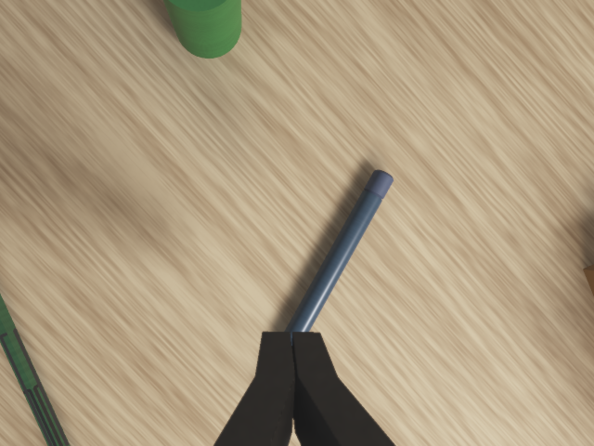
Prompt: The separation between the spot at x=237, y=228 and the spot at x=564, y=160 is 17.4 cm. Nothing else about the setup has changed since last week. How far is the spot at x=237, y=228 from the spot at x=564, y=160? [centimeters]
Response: 17.4 cm

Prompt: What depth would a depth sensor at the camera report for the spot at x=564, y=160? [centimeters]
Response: approximately 23.8 cm

